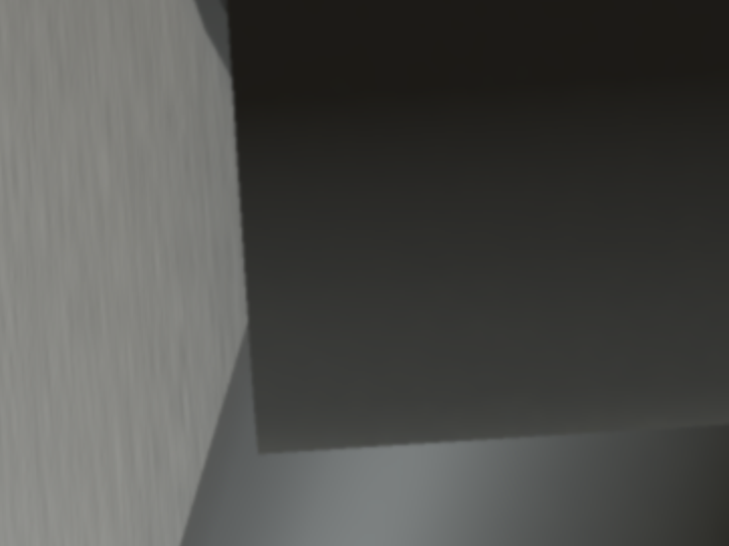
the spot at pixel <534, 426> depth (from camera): 55.4 cm
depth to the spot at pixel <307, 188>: 51.8 cm
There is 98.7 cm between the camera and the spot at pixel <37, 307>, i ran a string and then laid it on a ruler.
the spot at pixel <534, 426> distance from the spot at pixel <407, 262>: 4.2 cm
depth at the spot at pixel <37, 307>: 98.7 cm
